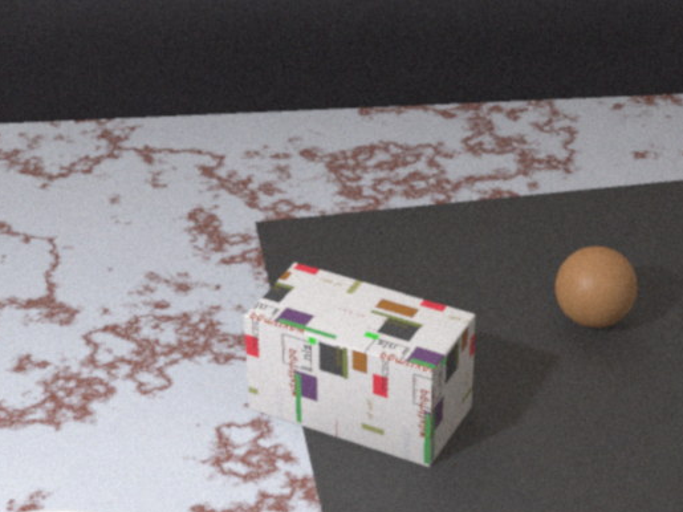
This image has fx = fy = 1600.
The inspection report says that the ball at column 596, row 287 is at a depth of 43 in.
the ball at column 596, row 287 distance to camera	43 in
